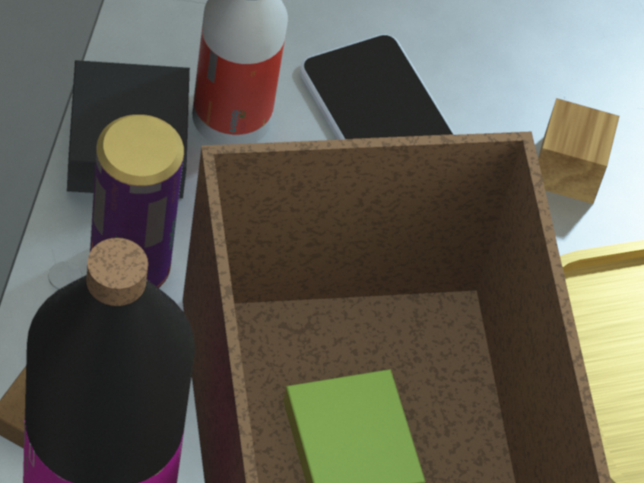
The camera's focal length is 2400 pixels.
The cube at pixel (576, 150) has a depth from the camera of 160 cm.
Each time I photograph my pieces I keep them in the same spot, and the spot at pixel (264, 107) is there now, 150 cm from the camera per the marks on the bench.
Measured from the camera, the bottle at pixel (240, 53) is 144 cm away.
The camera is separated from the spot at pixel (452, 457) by 141 cm.
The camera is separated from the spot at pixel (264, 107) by 150 cm.
